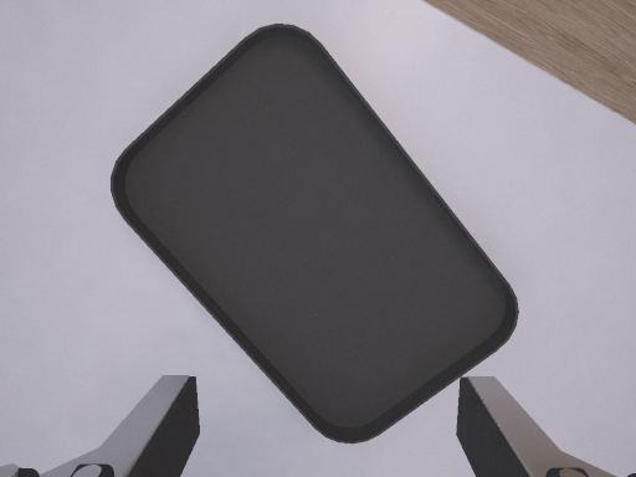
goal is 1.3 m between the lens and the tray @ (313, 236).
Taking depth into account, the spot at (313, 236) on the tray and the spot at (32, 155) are 0.211 m apart.
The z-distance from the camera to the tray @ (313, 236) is 0.291 m.
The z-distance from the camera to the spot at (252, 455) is 0.327 m.
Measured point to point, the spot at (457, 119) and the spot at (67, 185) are 0.284 m apart.
